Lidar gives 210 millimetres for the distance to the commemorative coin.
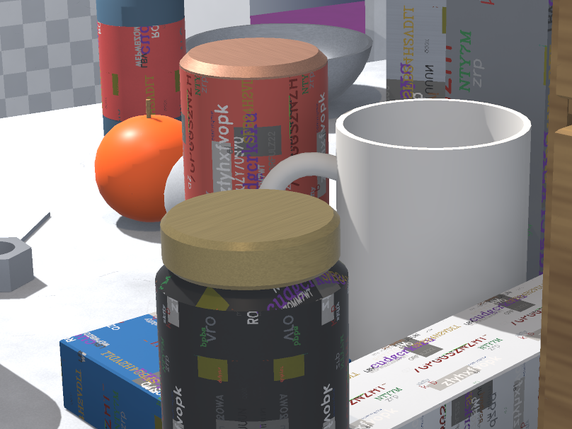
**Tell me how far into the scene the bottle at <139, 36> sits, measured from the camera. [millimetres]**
Roughly 970 millimetres from the viewpoint.

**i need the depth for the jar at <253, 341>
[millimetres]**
Depth: 458 millimetres.

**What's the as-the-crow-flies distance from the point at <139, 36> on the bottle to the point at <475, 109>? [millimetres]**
The distance is about 345 millimetres.

